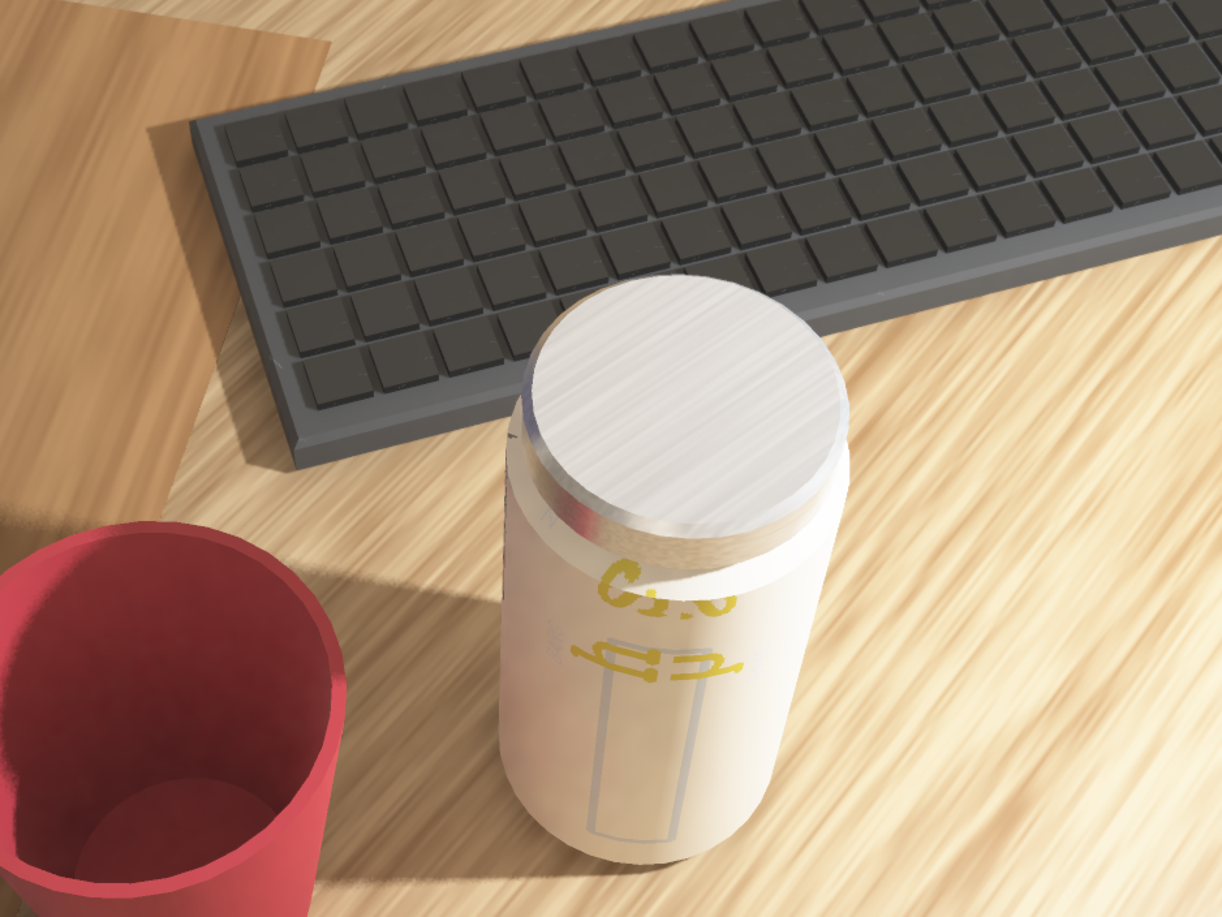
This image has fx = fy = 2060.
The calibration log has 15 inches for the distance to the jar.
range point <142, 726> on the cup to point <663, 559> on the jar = 6 inches
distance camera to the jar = 15 inches
